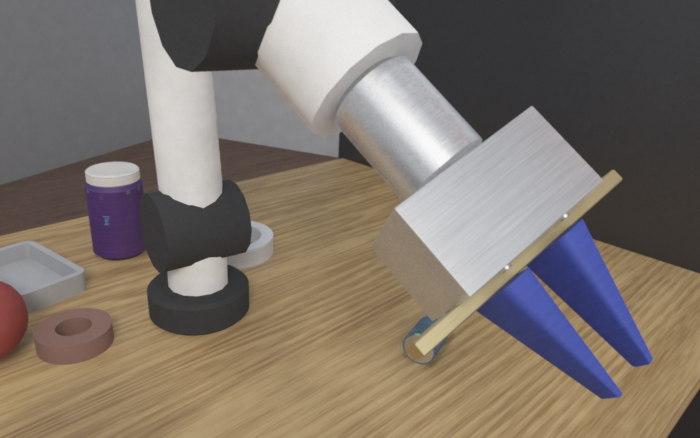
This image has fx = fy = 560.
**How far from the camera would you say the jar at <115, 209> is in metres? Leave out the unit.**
0.68

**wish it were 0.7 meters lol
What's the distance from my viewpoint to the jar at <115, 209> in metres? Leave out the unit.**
0.68

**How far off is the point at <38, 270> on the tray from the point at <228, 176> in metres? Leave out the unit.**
3.083

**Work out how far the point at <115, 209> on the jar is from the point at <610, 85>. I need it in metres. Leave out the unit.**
0.672

